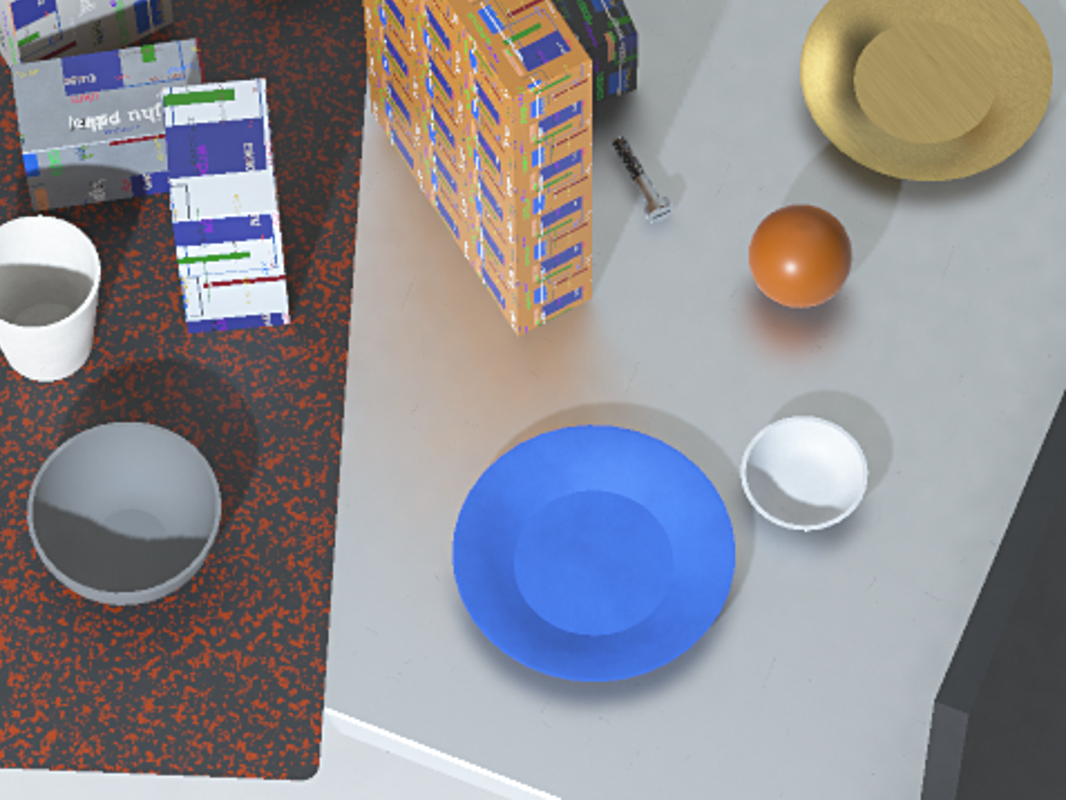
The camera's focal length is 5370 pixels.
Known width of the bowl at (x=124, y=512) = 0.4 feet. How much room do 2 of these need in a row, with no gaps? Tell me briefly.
That would be 0.8 feet.
